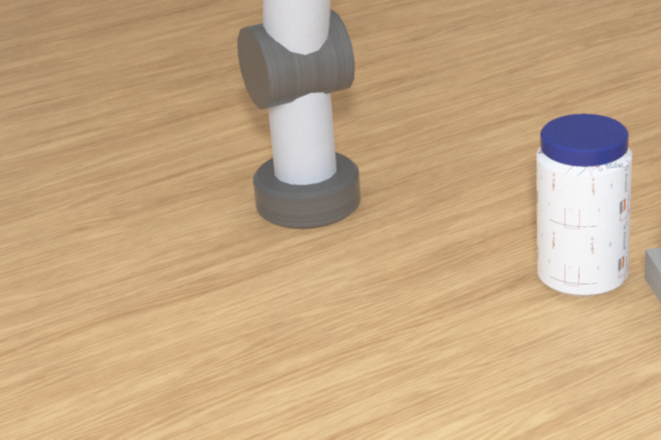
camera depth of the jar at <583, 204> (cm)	107
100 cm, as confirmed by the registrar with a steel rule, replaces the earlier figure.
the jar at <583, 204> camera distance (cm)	100
